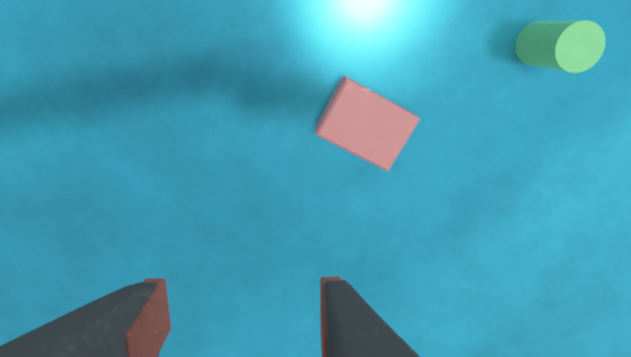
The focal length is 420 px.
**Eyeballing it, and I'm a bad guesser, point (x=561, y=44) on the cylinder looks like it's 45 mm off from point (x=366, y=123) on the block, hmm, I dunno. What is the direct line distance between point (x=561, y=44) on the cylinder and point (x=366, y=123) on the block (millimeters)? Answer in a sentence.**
The direct distance between point (x=561, y=44) on the cylinder and point (x=366, y=123) on the block works out to 99 mm.

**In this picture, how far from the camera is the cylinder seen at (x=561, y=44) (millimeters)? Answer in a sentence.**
The z-distance from the camera to the cylinder seen at (x=561, y=44) is 195 mm.

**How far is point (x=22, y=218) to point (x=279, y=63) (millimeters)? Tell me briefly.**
As the crow flies, point (x=22, y=218) to point (x=279, y=63) is 186 mm.

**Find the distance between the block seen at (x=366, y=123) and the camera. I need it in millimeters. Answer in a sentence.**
In camera coordinates, the block seen at (x=366, y=123) has a depth of 227 mm.

